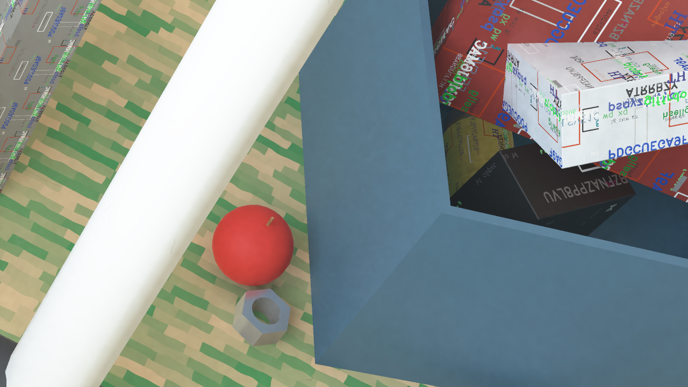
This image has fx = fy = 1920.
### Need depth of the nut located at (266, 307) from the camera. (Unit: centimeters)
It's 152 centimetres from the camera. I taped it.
152 centimeters

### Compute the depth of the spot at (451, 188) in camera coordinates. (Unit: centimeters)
About 164.9 centimeters

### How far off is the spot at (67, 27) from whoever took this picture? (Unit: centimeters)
About 131.7 centimeters

